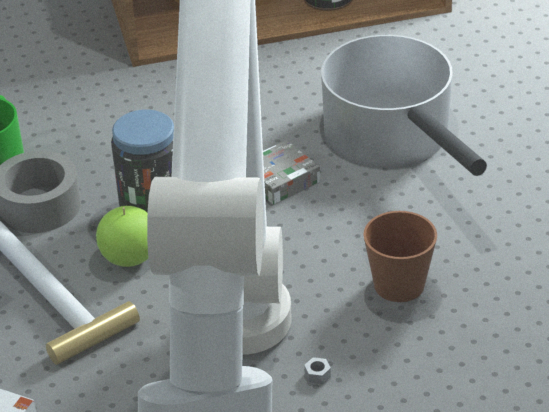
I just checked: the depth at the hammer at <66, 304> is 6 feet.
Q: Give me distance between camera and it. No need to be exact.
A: That's 6 feet.
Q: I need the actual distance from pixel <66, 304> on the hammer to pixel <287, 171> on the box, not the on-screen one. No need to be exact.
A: It comes to 1 foot.
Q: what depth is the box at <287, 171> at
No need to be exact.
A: Depth: 7 feet.
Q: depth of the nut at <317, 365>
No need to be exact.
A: 6 feet from the camera.
